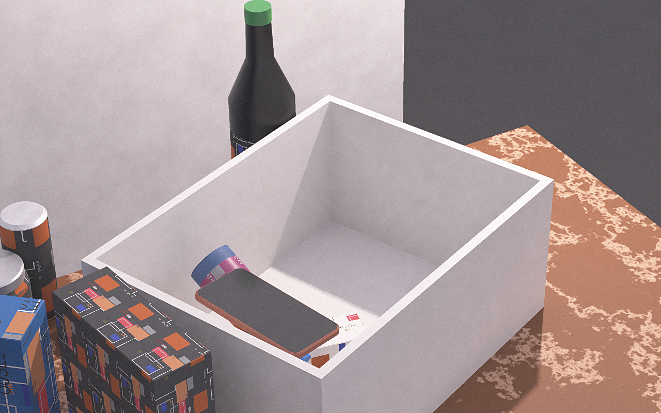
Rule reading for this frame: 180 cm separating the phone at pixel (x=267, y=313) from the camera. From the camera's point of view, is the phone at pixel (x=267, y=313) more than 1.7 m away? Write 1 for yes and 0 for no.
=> 1
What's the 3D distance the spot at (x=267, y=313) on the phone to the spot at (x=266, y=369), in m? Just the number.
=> 0.13
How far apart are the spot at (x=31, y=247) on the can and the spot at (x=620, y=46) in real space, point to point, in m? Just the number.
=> 2.82
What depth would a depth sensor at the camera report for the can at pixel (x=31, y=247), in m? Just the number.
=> 1.95
